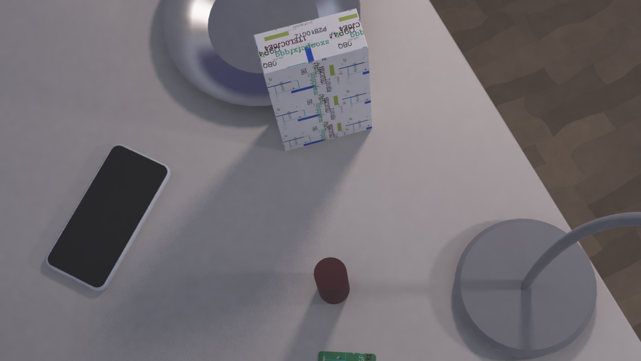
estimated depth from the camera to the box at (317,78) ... 86.3 cm
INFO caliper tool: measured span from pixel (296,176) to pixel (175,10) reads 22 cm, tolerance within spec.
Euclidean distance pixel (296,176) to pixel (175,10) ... 22 cm
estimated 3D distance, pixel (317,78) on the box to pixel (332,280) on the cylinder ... 17.9 cm
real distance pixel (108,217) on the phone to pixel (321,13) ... 30.2 cm
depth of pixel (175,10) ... 103.5 cm
